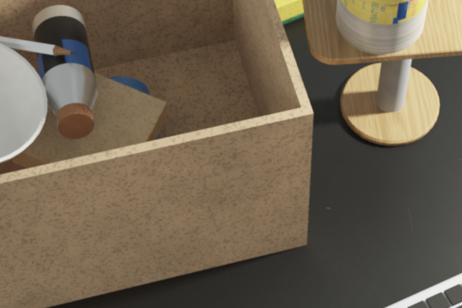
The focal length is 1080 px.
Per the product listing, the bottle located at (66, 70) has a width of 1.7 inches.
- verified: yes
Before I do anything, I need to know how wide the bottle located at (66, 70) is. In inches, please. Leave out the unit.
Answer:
1.7
